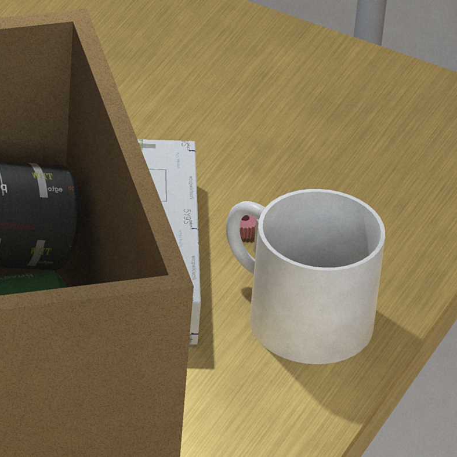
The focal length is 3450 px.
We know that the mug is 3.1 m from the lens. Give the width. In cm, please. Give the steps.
Depth = 310.0 cm (your figure)
Endpoints: (252, 289), (381, 263)
Apparent span = sqrt((381 - 252)^2 + (289 - 263)^2) = 132 px
True span = depth * apparent span / focal length = 310.0 * 132 / 3450 = 11.9 cm
